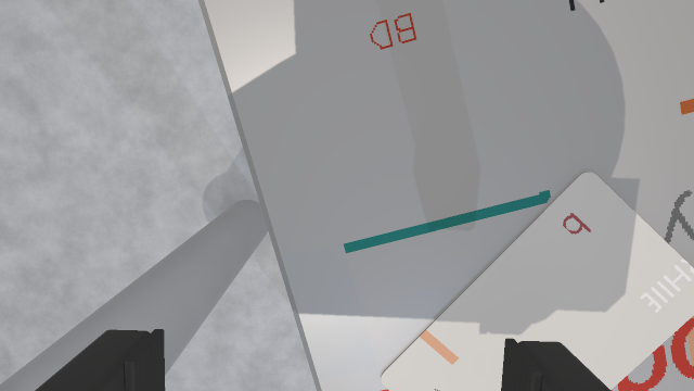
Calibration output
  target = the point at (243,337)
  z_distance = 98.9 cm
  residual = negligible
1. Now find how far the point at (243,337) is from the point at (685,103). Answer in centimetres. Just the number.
97.3
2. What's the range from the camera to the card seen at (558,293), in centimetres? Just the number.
13.5
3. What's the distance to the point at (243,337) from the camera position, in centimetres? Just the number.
98.9
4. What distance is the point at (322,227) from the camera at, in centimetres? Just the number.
13.3
